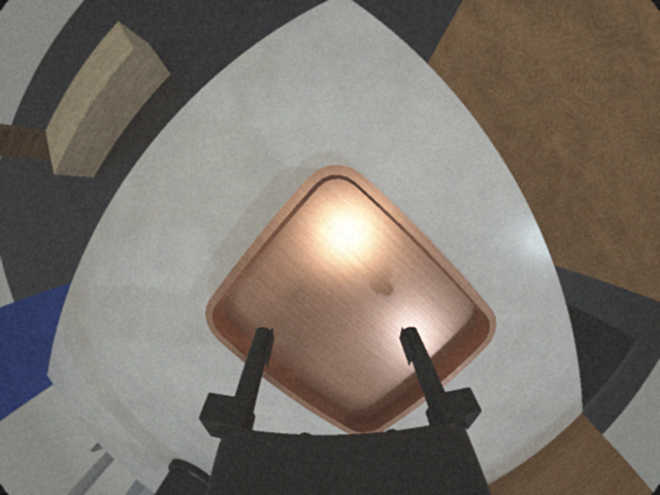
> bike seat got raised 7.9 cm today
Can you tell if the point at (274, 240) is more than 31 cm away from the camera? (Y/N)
N
